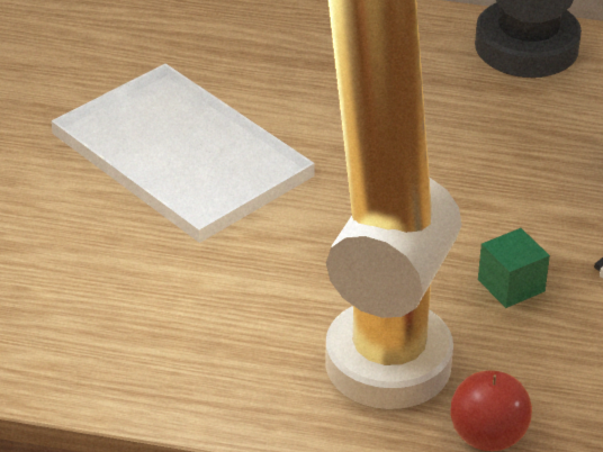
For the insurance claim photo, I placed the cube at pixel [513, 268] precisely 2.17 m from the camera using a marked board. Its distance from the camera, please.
2.17 m
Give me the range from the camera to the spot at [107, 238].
2.3 m
